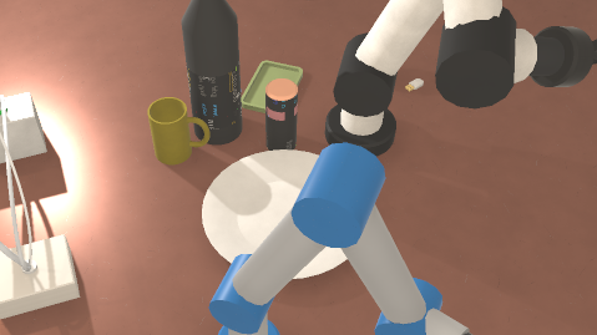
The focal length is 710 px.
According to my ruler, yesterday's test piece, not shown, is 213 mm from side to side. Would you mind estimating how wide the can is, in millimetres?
51 mm

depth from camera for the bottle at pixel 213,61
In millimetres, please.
1117 mm

